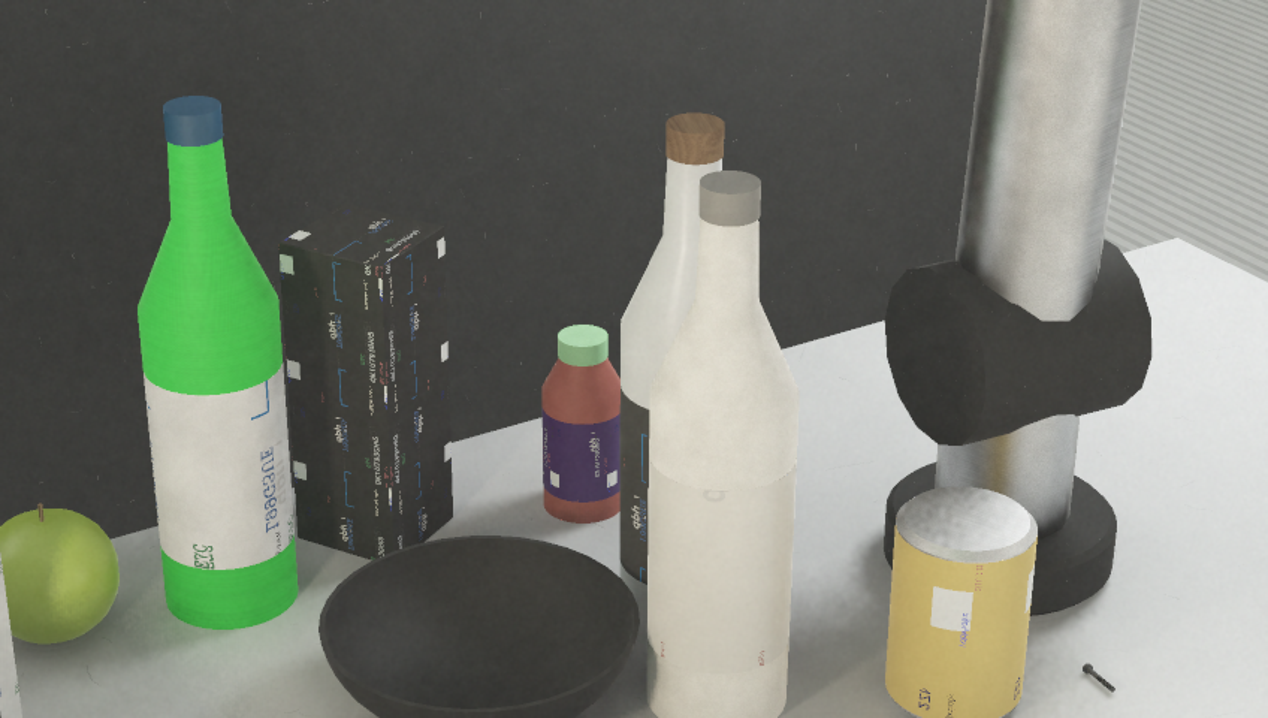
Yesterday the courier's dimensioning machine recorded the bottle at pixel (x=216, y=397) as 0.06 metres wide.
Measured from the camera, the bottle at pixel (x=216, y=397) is 1.03 metres away.
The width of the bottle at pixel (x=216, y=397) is 0.06 metres.
